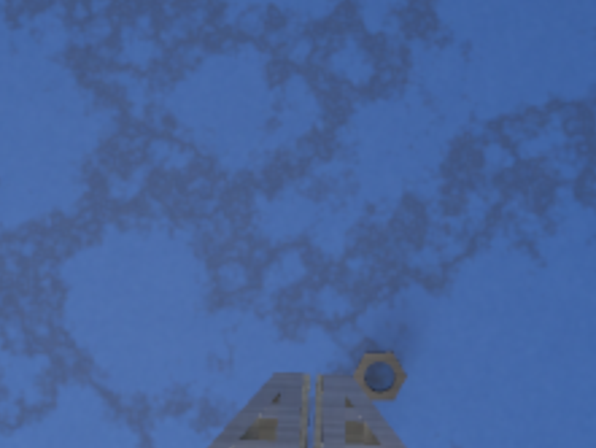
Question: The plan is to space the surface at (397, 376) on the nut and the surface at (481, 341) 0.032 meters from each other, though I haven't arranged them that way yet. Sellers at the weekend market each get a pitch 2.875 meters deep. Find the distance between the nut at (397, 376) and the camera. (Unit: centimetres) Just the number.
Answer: 27.3

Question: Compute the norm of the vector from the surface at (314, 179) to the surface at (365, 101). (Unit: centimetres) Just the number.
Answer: 2.6

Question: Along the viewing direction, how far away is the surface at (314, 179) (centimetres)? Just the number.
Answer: 28.5

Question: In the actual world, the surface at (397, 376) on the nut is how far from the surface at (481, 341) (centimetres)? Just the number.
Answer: 2.6

